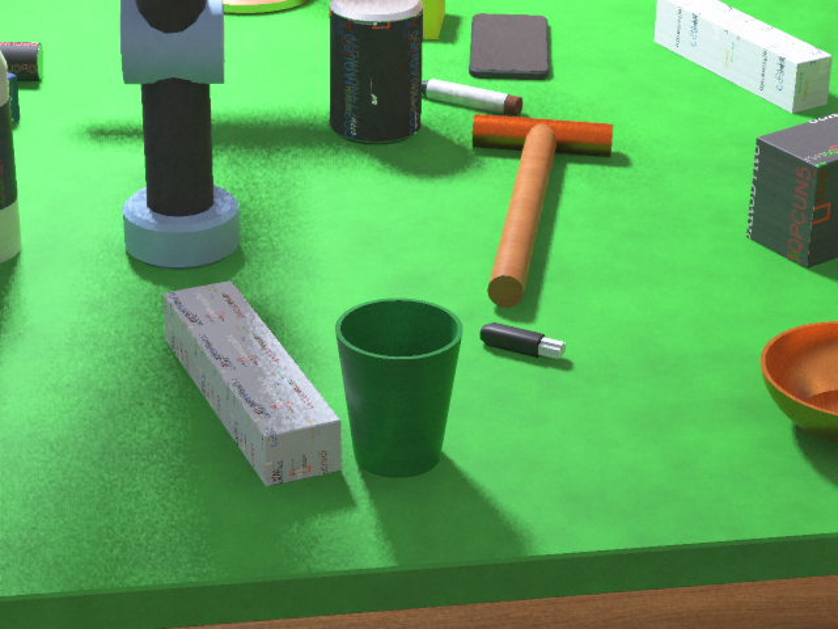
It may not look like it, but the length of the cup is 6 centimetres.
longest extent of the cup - 6 centimetres
